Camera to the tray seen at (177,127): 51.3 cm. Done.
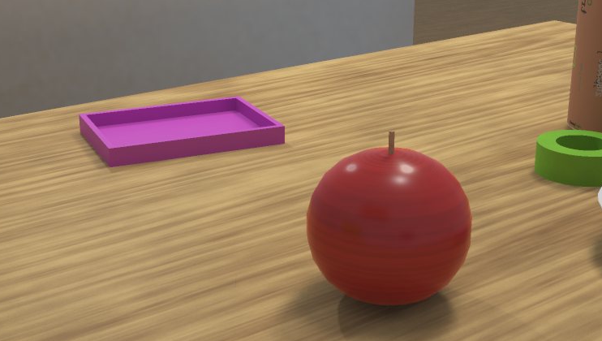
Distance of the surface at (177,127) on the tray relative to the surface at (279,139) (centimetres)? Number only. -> 5.9
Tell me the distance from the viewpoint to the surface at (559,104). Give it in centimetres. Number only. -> 56.6
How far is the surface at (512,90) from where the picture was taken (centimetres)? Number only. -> 59.6
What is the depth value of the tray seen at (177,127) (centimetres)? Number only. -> 51.3
